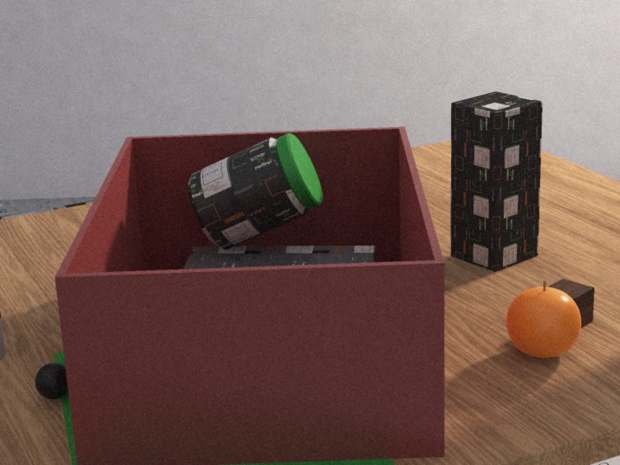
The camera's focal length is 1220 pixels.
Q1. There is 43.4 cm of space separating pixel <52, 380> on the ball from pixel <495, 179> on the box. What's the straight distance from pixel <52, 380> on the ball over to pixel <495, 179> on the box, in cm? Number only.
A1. 43.4

